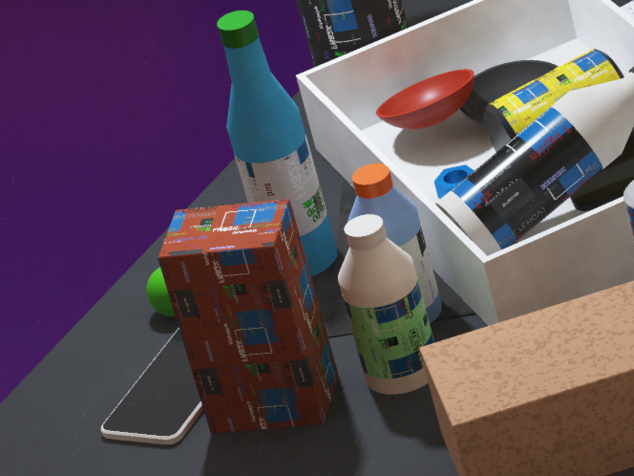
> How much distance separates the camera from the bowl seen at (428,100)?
Estimated at 10.7 ft.
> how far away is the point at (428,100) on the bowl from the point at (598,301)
I get 1.5 ft.
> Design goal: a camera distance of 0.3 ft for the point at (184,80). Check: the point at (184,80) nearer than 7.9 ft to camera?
nope
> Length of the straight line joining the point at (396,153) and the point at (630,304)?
It's about 1.5 ft.
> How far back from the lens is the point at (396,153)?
Somewhere near 10.6 ft.
